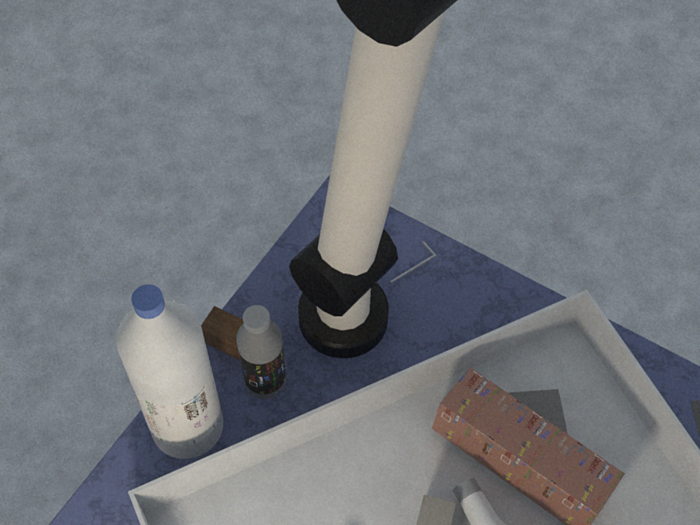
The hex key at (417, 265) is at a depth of 137.2 cm.
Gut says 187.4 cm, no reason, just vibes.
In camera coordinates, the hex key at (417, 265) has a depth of 137.2 cm.
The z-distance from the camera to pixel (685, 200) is 227.8 cm.
